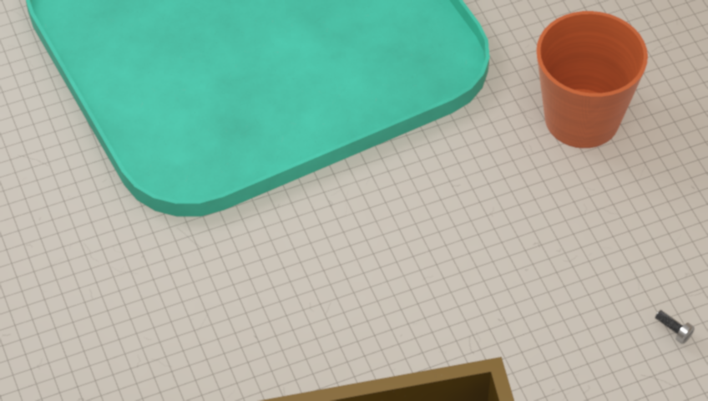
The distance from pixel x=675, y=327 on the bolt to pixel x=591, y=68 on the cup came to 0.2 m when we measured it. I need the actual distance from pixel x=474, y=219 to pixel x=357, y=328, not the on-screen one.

0.11 m

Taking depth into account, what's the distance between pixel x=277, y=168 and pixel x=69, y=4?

Straight line: 0.21 m.

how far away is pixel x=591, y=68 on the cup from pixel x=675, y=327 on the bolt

0.2 m

